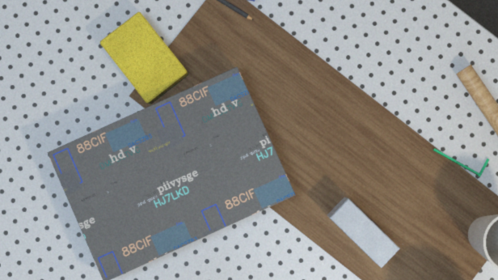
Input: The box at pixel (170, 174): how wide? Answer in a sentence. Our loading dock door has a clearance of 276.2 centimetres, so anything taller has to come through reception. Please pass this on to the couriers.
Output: My estimate is 18.9 centimetres.
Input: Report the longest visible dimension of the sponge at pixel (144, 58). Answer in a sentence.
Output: My estimate is 11.2 centimetres.
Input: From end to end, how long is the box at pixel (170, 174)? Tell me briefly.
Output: Around 27.9 centimetres, longest side.
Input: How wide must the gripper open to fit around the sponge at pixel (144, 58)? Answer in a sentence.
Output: It's about 7 centimetres across.
